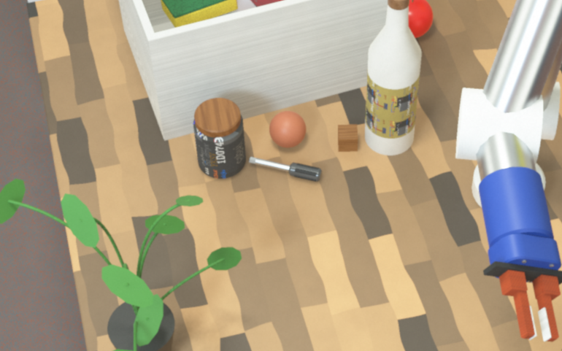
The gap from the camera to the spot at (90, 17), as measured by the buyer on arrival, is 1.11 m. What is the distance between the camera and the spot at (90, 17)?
1.11 m
